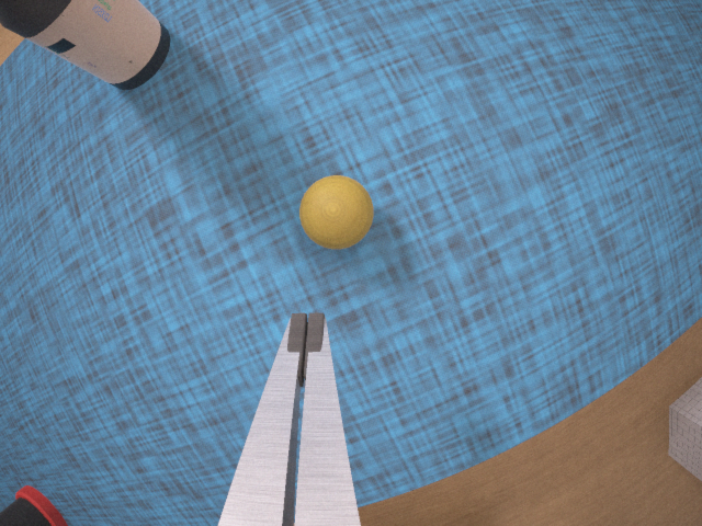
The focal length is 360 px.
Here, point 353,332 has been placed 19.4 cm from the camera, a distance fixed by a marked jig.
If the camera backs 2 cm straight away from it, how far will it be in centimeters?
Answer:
That would be 21.4 cm.
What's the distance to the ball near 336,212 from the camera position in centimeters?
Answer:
Depth: 15.3 cm.
